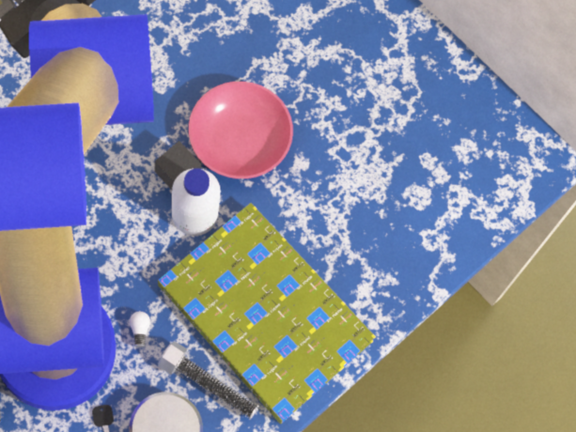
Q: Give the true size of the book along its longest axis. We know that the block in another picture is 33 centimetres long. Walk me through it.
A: Distance ≈ 178.8 cm
Opposite edges: (203, 241), (328, 381)
Size in pixels = √((328 − 203)² + (381 − 241)²) = 188 px
Focal length ≈ 1510 px
Real size = distance × size in pixels ÷ focal length = 178.8 × 188 ÷ 1510 = 22.3 cm
